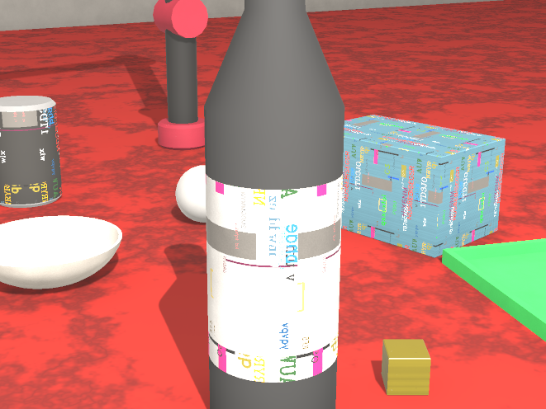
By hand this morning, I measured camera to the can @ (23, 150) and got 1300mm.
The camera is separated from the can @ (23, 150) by 1300mm.
